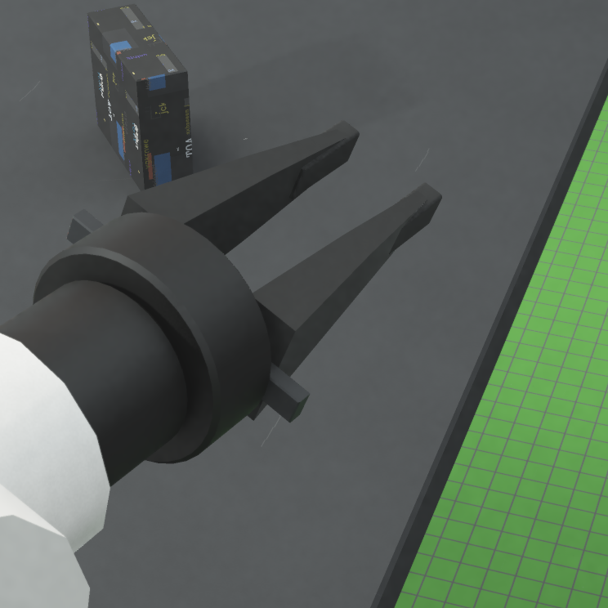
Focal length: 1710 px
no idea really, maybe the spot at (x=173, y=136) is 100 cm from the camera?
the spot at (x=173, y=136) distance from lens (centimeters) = 91
